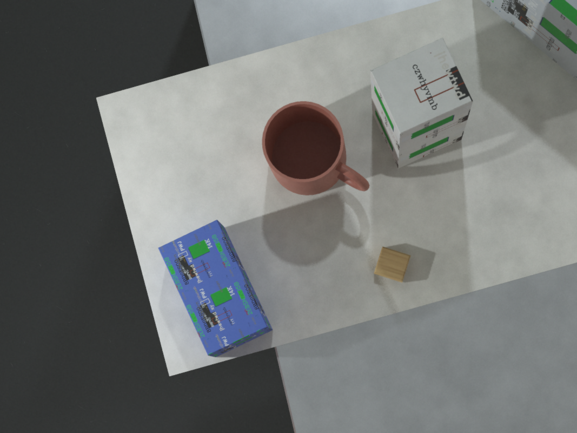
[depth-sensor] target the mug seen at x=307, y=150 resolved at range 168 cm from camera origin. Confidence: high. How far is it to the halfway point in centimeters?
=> 84
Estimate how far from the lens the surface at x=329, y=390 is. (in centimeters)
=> 165
